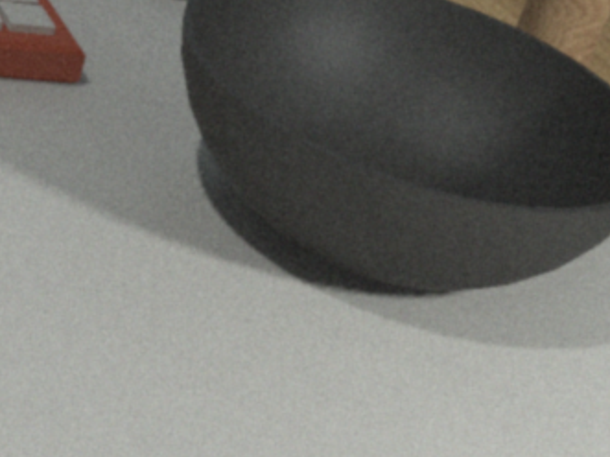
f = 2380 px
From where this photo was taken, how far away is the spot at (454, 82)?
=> 83 centimetres
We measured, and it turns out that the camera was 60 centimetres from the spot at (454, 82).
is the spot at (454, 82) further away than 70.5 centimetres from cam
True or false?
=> false
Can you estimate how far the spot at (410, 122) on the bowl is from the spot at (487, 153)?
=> 2.1 centimetres
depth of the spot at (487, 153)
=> 59.2 centimetres
